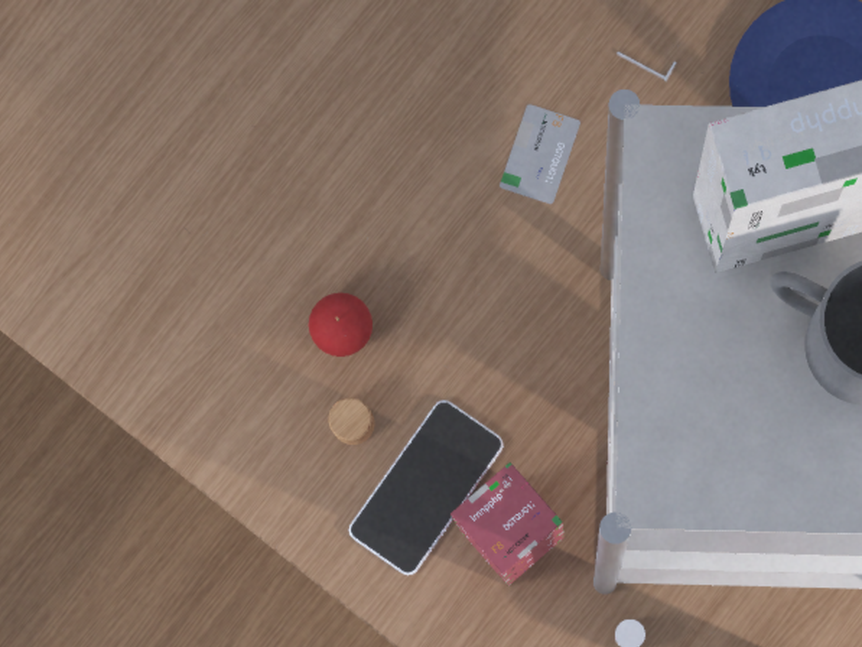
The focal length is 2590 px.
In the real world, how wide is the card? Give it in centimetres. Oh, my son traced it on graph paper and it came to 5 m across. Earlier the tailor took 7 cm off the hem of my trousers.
I think there's been a mix-up: it looks like 5 cm, not 5 m.
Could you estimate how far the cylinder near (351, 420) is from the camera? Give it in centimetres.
241 cm
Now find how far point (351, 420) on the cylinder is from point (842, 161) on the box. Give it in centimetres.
91 cm
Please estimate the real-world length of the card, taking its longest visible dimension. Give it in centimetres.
9 cm
